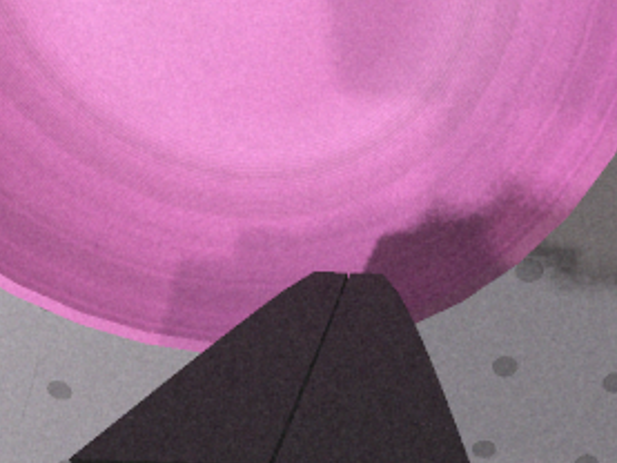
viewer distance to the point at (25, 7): 0.146 m
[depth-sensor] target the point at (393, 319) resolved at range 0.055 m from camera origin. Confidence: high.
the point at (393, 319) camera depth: 0.055 m
